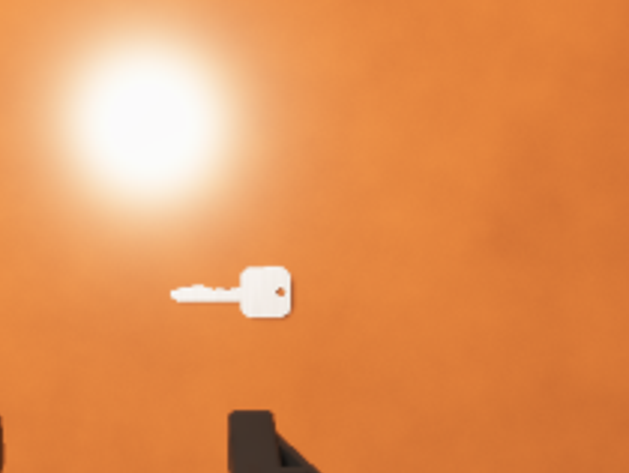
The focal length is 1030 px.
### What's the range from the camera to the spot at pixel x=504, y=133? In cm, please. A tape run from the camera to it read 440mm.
44 centimeters

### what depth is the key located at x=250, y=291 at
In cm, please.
43.3 centimeters

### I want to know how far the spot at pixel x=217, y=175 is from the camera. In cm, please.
43.7 centimeters

